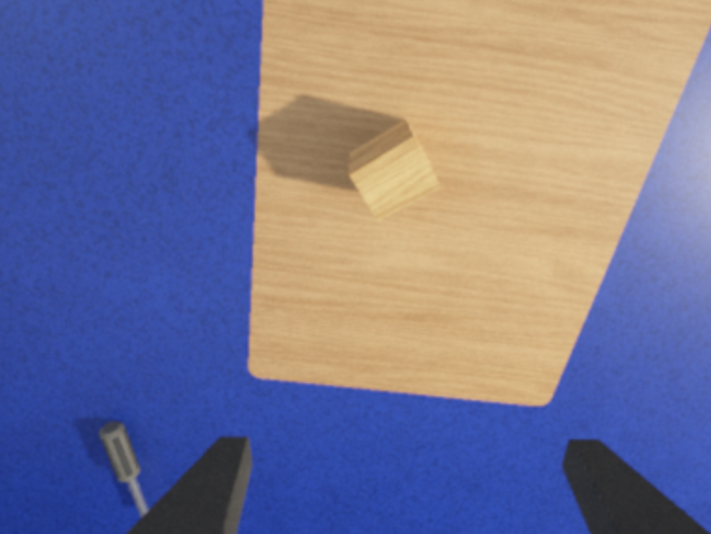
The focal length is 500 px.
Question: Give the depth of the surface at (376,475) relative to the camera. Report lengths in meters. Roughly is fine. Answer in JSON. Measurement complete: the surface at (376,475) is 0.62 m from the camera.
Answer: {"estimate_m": 0.62}

